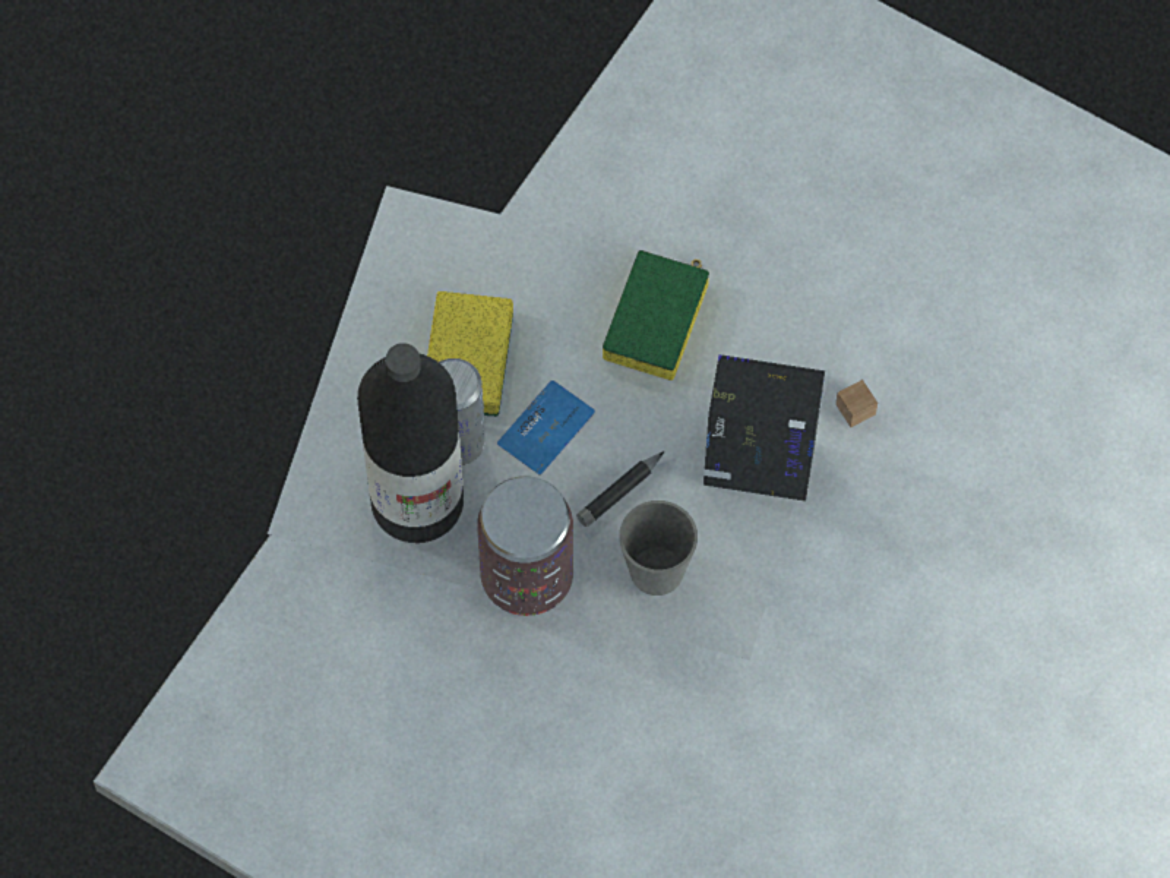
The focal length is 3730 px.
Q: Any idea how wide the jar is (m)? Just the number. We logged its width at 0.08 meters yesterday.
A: 0.08
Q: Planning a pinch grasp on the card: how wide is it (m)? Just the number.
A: 0.05
